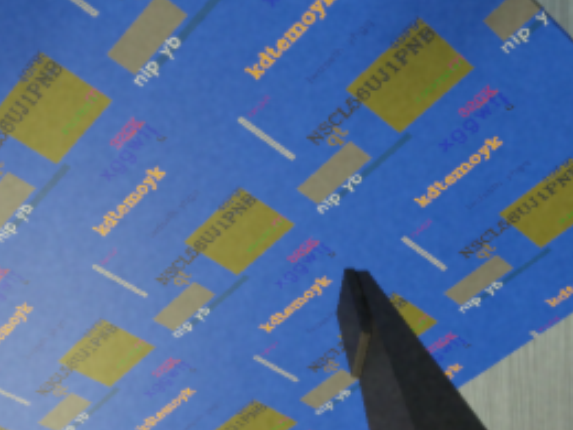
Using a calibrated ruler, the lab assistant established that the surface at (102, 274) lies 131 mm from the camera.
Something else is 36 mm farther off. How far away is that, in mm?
Going by the figure you gave, it's 167 mm.

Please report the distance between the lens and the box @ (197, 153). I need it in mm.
Depth: 116 mm.

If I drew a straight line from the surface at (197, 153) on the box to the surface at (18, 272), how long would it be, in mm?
Straight line: 45 mm.

